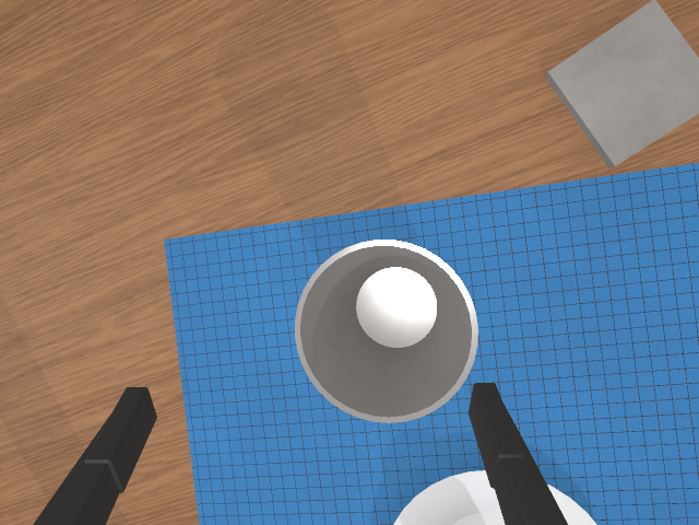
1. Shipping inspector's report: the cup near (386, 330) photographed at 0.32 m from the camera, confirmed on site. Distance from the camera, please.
0.32 m
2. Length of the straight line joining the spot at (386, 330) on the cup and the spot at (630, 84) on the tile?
0.229 m
